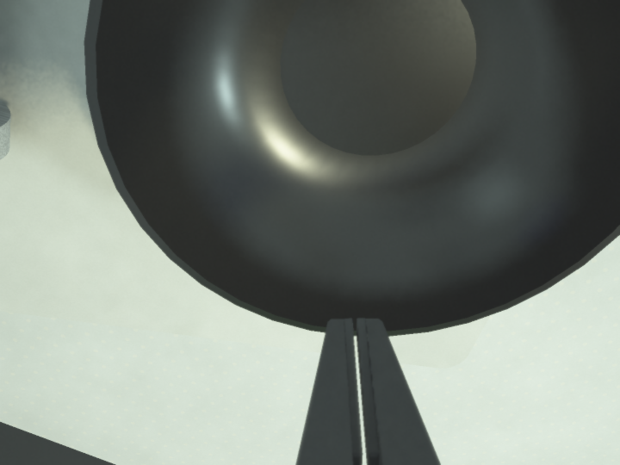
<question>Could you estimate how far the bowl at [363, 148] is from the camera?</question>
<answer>8.6 inches, roughly.</answer>
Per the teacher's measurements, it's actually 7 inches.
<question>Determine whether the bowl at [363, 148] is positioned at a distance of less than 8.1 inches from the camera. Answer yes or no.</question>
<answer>Yes.</answer>
